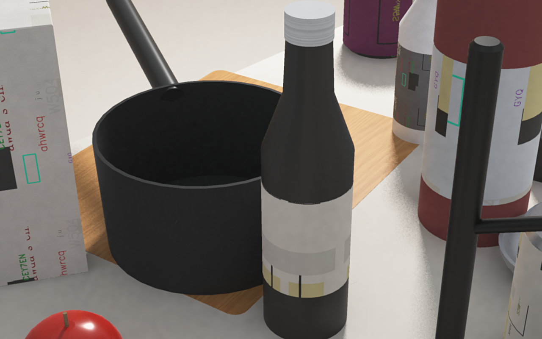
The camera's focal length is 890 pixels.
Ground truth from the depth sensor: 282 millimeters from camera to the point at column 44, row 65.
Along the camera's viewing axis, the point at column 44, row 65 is 282 millimeters out.
